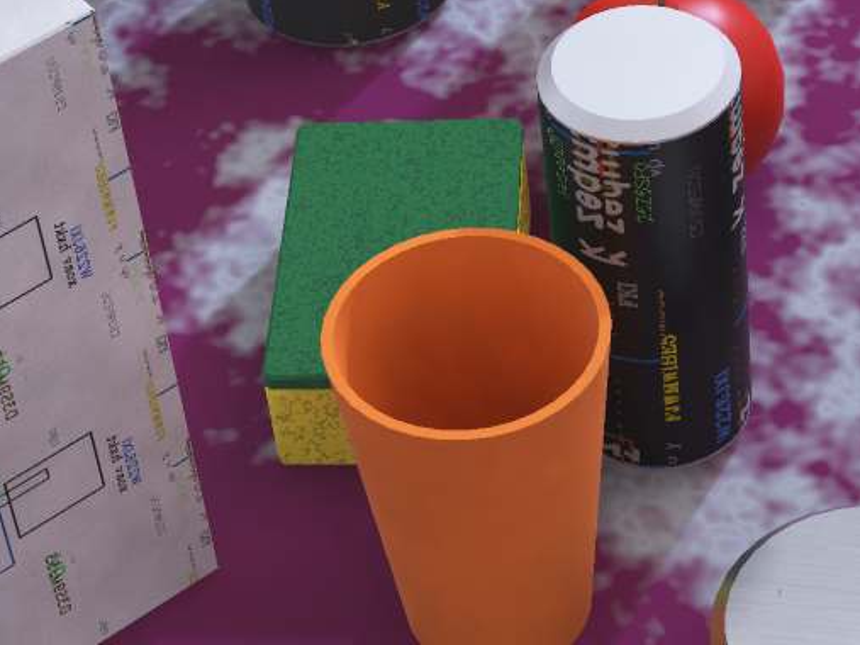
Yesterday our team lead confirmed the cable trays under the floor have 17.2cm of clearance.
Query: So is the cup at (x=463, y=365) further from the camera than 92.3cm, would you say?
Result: no
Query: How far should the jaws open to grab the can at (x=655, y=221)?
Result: 5cm
